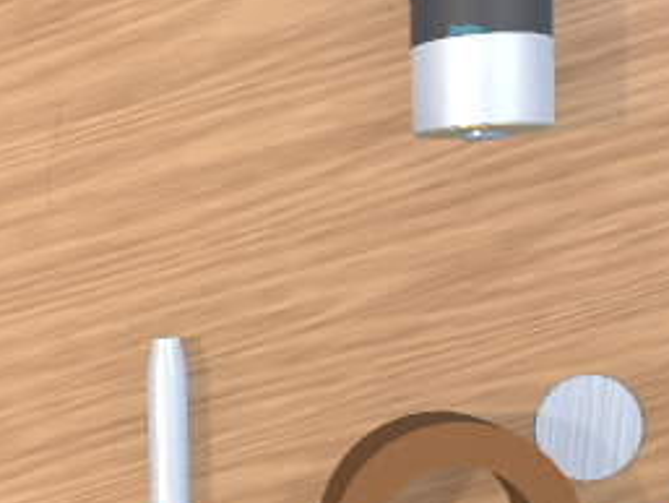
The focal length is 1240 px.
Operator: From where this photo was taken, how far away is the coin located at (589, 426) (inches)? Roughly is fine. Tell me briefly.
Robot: The z-distance from the camera to the coin located at (589, 426) is 10 in.
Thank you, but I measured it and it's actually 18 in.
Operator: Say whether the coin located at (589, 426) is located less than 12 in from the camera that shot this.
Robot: No.
